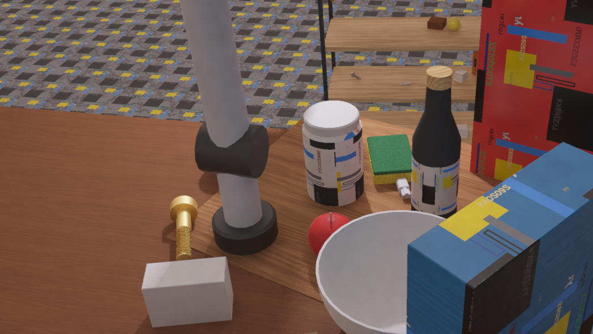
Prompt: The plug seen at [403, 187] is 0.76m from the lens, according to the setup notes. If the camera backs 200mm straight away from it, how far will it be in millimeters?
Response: 960

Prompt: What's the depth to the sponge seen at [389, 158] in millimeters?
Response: 793

